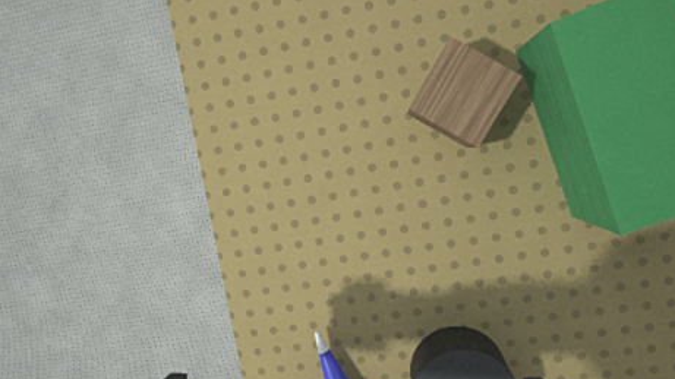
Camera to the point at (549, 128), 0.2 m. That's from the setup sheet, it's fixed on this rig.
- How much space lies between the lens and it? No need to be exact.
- 0.2 m
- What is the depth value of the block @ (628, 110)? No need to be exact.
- 0.16 m
